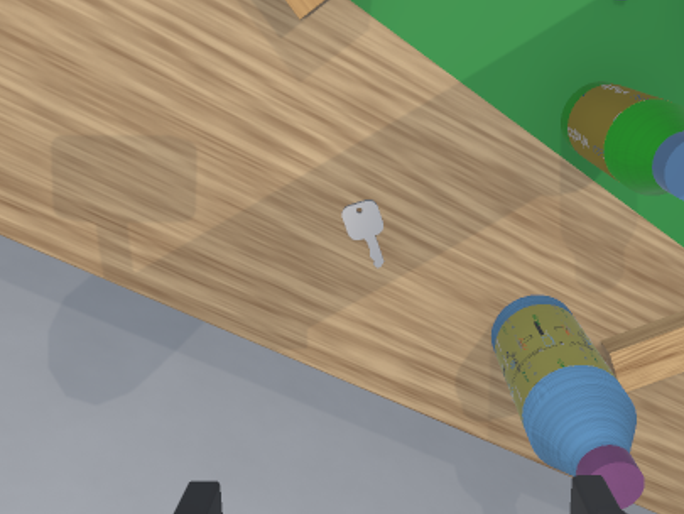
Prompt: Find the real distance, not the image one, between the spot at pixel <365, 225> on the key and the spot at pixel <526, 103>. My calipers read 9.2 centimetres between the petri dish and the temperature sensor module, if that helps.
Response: About 12.8 centimetres.

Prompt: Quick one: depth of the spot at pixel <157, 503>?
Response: About 48.9 centimetres.

